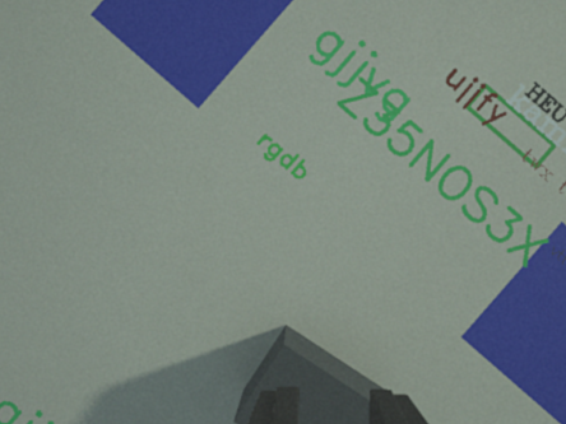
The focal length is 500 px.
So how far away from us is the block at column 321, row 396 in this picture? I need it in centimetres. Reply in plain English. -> The depth of the block at column 321, row 396 is 18.1 cm.
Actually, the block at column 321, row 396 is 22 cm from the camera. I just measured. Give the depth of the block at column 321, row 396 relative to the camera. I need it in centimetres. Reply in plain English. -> Relative to the camera, the block at column 321, row 396 sits at a depth of 22 cm.
